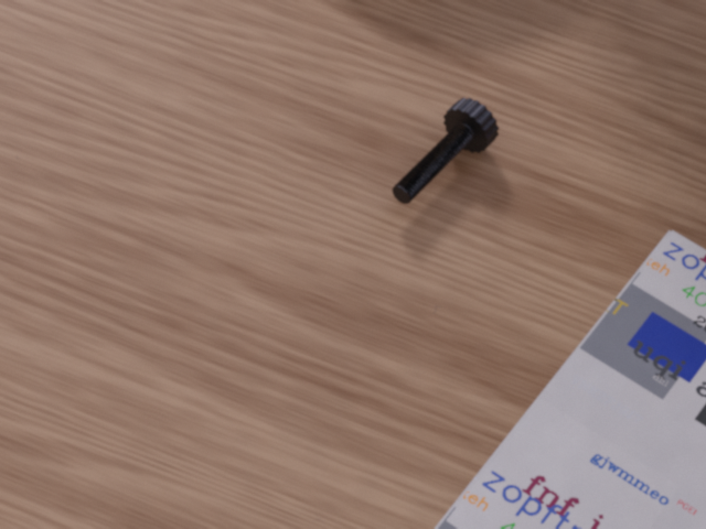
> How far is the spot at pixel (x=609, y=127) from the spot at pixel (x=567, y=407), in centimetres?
The distance is about 13.3 centimeters.
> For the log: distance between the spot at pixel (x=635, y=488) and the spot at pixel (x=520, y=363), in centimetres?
The distance is about 6.4 centimeters.
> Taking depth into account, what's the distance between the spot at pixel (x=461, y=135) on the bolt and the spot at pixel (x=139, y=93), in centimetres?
11.6 centimeters
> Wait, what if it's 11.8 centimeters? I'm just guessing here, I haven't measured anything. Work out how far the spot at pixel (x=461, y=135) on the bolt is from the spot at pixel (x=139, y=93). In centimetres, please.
approx 11.6 centimeters
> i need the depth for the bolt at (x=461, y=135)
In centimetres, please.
Looks like 69.4 centimeters.
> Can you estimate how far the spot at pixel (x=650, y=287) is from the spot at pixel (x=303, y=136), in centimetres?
roughly 13.5 centimeters
